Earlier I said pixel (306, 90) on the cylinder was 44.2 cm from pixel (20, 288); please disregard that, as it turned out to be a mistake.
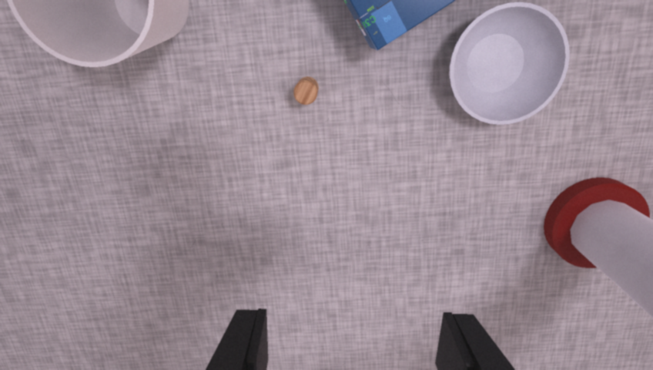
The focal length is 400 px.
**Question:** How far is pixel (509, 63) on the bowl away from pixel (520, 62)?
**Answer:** Around 0.9 cm

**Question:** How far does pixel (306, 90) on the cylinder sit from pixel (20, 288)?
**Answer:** Around 38.5 cm

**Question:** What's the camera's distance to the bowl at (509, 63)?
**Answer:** Around 34.7 cm

